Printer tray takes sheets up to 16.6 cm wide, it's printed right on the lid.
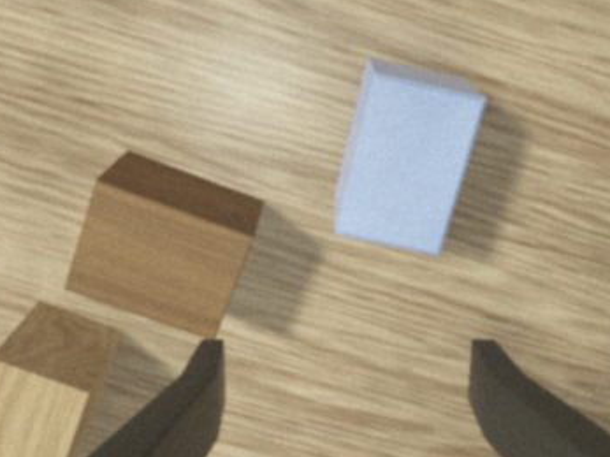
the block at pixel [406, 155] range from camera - 24.9 cm
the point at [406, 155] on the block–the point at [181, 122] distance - 9.7 cm
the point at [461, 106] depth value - 24.3 cm
